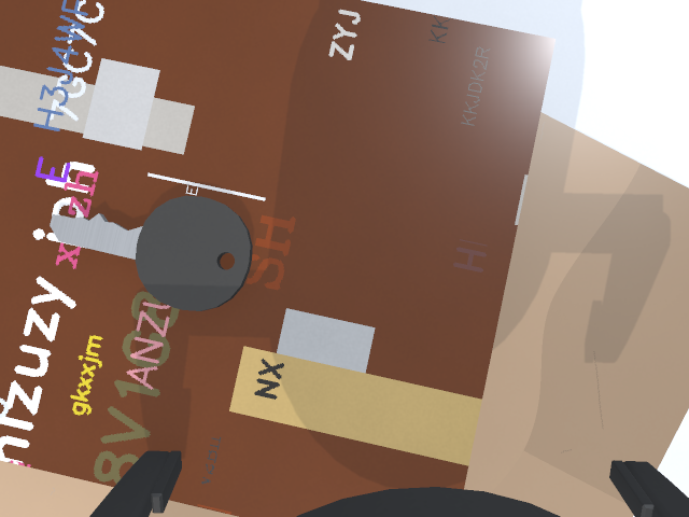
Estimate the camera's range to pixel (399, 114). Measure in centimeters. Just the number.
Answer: 14.8
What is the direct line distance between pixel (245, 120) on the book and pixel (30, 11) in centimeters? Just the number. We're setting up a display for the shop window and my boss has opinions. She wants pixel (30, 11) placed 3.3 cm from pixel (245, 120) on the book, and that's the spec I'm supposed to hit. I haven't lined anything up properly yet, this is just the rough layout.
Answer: 5.8
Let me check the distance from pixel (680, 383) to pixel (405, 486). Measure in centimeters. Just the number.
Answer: 7.8
